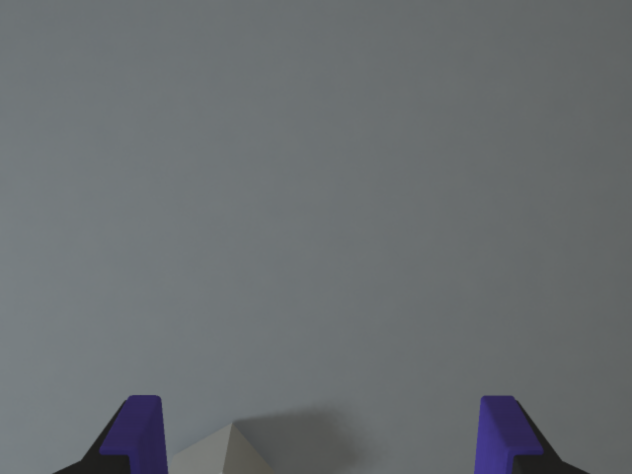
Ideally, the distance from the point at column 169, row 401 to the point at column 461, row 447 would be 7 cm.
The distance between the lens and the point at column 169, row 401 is 26 cm.
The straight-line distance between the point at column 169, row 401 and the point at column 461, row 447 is 13 cm.
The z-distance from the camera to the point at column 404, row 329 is 25 cm.
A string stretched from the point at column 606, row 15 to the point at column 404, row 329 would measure 14 cm.
